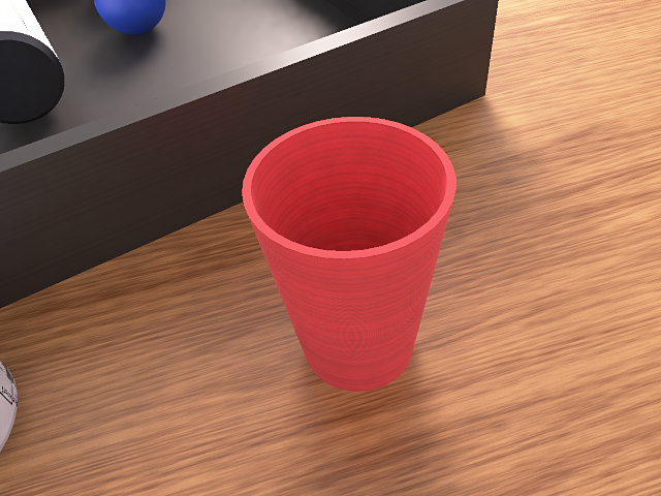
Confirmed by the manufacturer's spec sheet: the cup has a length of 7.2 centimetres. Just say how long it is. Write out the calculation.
Real size = 7.2 cm (from the question)
No estimate is needed, so the answer is 7.2 cm.
